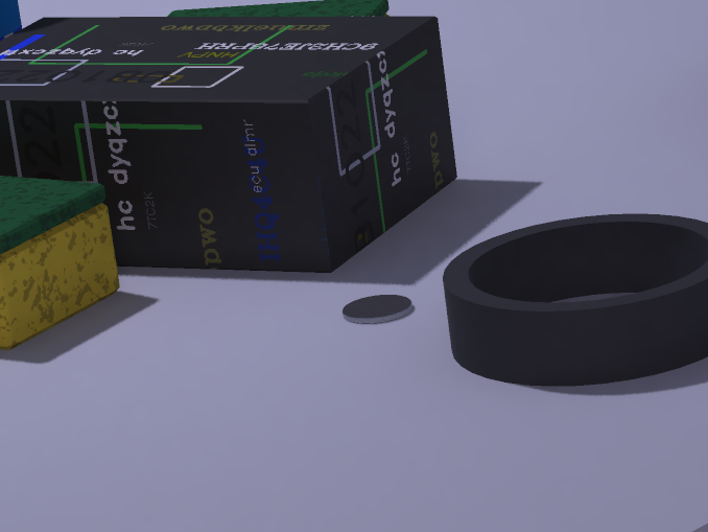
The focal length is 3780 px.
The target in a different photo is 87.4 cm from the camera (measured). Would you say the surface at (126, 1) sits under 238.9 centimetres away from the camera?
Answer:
yep
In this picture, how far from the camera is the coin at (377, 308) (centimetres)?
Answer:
122.2 centimetres
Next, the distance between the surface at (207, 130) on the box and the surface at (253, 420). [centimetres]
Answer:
16 centimetres
